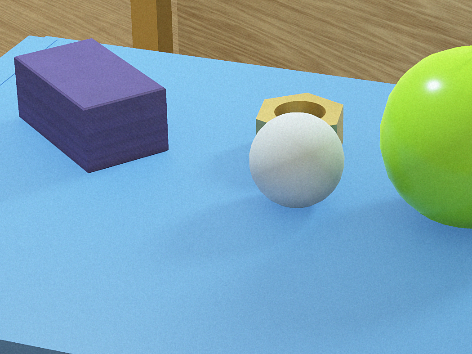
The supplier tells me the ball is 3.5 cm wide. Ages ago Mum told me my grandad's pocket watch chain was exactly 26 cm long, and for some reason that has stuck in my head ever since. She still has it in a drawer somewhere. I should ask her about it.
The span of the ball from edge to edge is 3.5 cm.
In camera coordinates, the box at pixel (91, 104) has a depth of 62.7 cm.
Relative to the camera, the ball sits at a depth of 59 cm.
